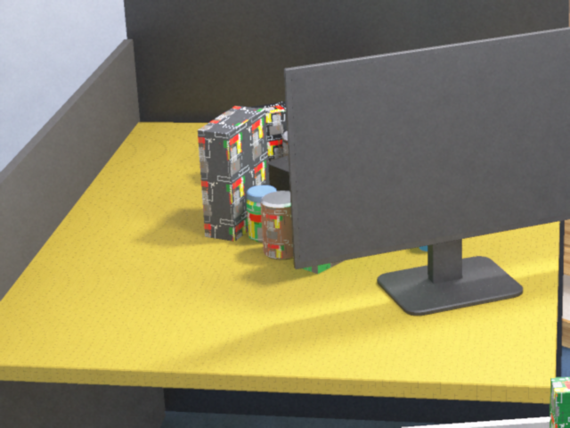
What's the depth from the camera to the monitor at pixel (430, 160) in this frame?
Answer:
263 centimetres
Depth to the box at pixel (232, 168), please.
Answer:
291 centimetres
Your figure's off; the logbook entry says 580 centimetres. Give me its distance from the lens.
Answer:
580 centimetres
